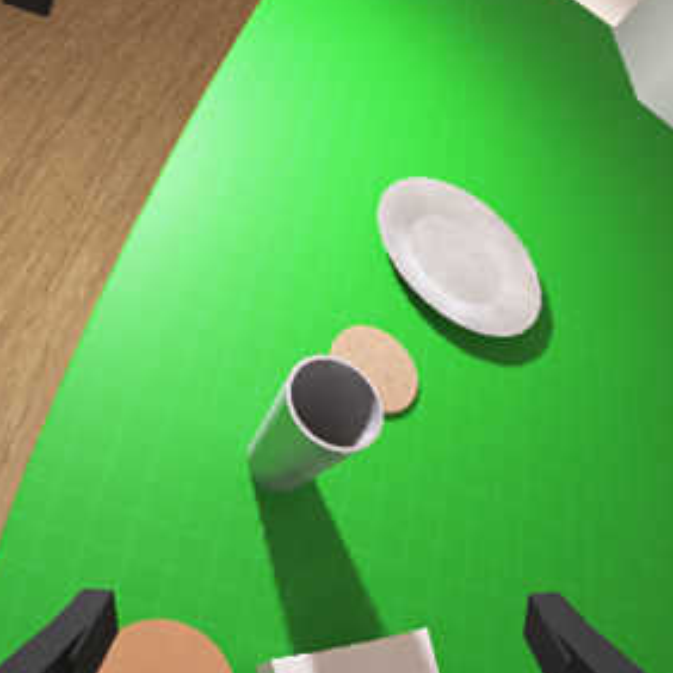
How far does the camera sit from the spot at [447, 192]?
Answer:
Around 77.9 cm.
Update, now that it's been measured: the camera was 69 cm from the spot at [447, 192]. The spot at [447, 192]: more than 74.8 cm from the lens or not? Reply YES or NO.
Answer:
NO.
